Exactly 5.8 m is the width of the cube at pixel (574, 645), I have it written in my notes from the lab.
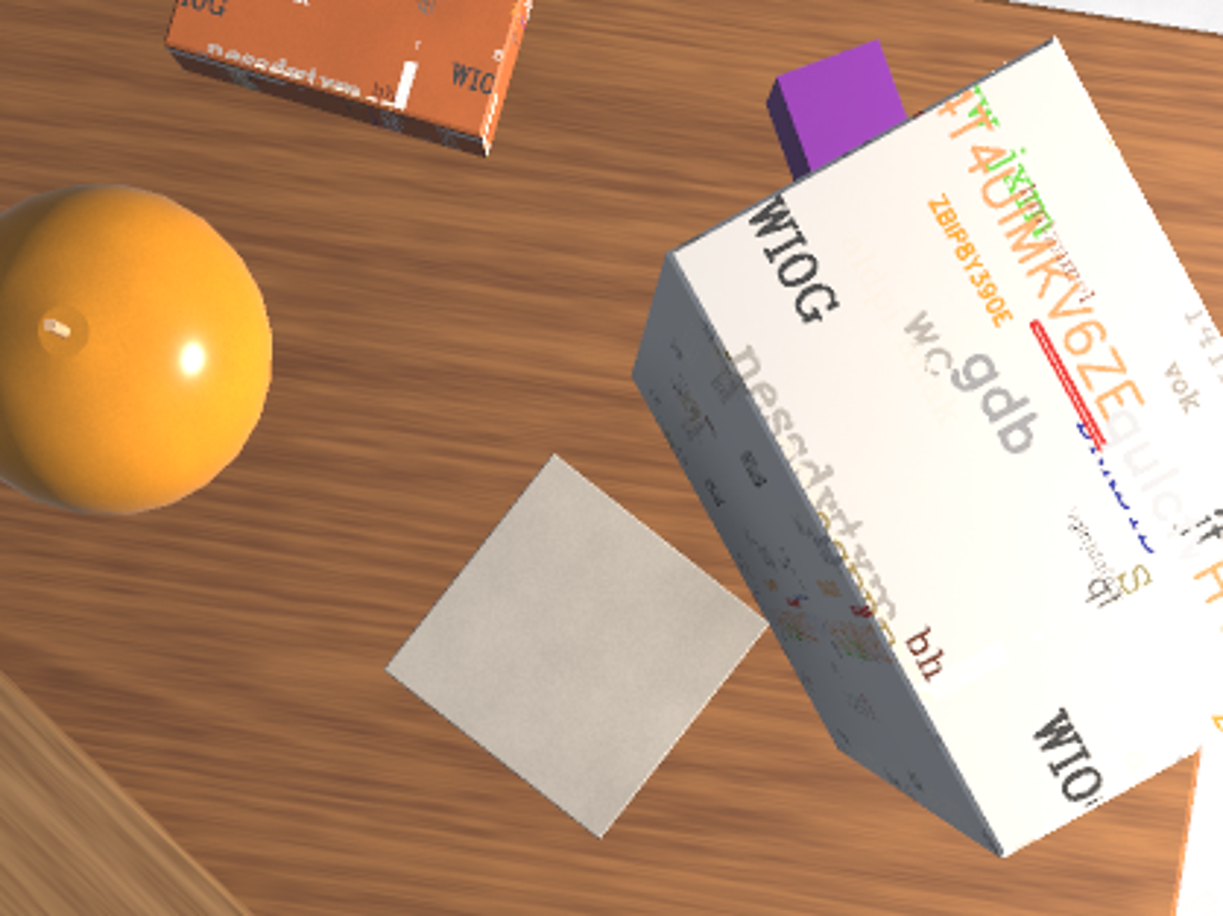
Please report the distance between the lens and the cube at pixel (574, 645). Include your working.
5.8 m can't be right, so I'll go by the picture.
True span ≈ 5.8 cm
Endpoints: (468, 561), (684, 731)
Span in the image = √((684 - 468)² + (731 - 561)²) = 275 px
Focal length ≈ 1840 px
Distance from the camera = focal length · true span / span in the image = 1840 · 5.8 / 275 = 38.8 cm
